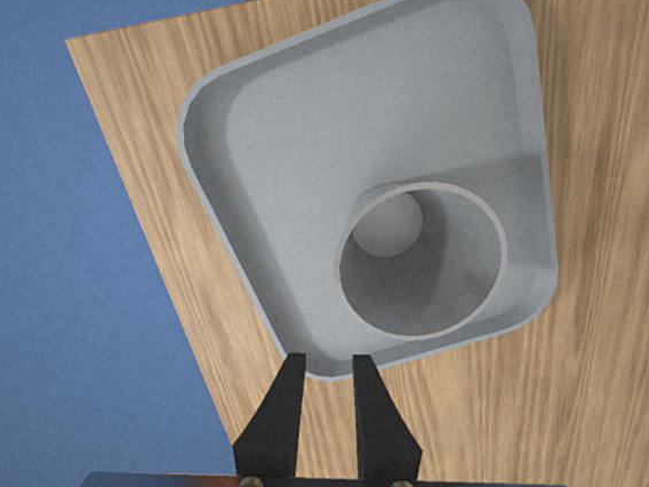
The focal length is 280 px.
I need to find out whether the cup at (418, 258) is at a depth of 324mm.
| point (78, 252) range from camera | 1162mm |
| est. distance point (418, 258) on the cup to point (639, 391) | 304mm |
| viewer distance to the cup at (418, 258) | 207mm |
